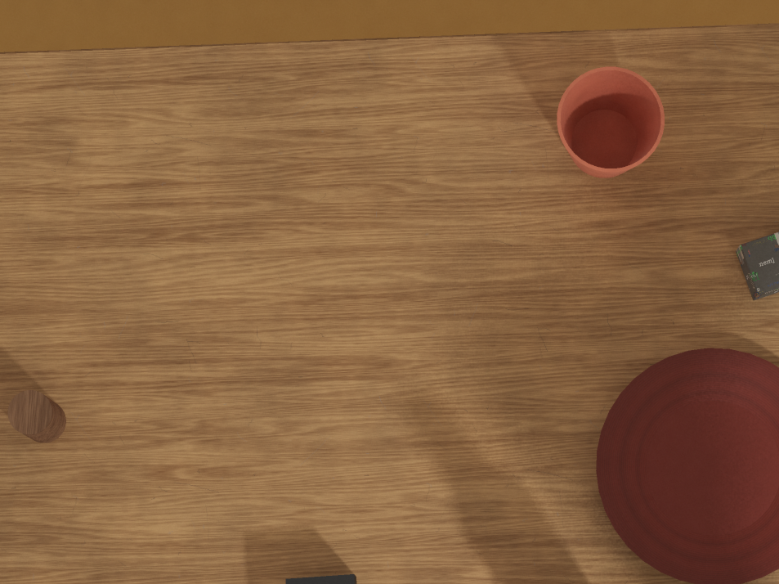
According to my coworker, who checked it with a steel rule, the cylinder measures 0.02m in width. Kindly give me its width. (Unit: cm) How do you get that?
Actual span = 2.0 cm (as stated)
So the width is 2.0 cm.
